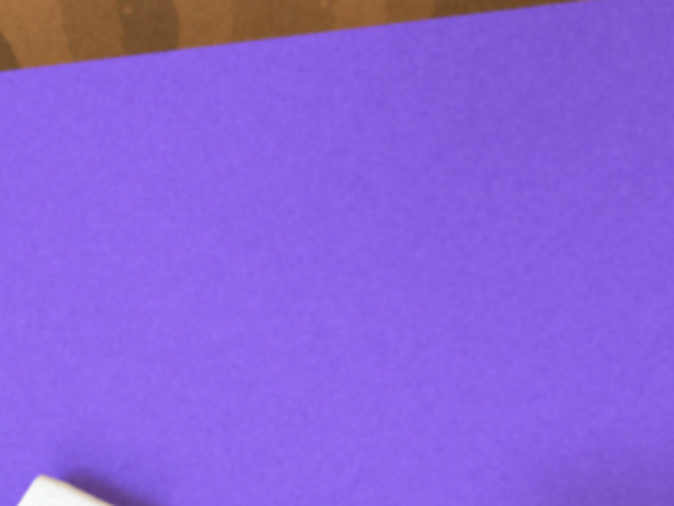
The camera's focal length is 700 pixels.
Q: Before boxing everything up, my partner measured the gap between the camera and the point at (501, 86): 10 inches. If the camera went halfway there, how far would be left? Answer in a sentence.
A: That comes to 5 inches.
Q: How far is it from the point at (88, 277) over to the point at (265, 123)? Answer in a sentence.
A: Going straight from the point at (88, 277) to the point at (265, 123) covers 3.2 inches.
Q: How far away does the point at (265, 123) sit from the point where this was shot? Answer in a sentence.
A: The point at (265, 123) has a depth from the camera of 9.4 inches.
